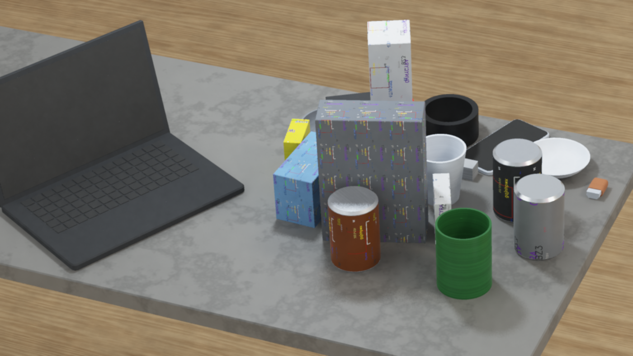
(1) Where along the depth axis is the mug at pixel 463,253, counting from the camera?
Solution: 2.95 metres.
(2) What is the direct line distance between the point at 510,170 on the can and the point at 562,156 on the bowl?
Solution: 0.22 metres.
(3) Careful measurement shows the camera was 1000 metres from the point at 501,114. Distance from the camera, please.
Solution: Roughly 5.14 metres. The 1000 metres figure must have the wrong number or unit.
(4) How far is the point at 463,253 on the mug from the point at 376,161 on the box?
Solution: 0.2 metres.
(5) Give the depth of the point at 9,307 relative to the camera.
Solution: 4.58 metres.
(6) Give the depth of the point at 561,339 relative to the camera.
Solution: 4.39 metres.
